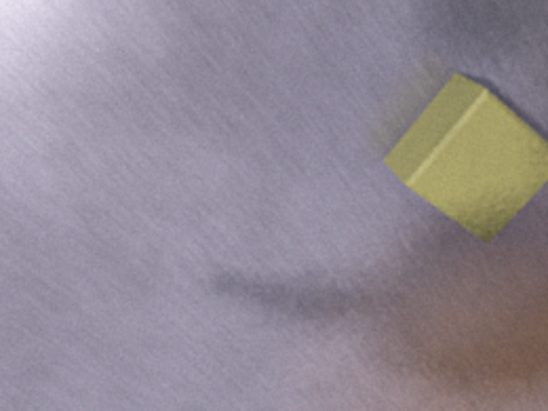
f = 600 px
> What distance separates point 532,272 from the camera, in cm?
24.4 centimetres
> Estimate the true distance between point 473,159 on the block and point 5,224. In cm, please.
15.1 centimetres
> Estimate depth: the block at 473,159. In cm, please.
19.1 centimetres
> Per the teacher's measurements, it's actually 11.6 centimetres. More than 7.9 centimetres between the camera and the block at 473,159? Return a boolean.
True
